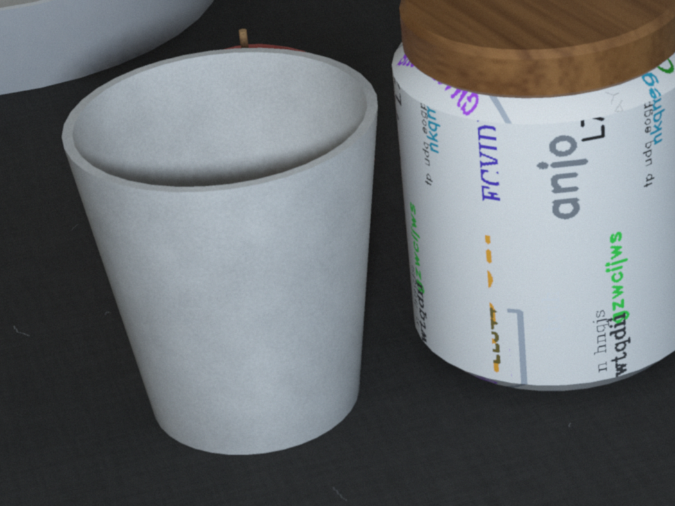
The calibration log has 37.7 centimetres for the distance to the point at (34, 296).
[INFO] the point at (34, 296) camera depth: 37.7 centimetres
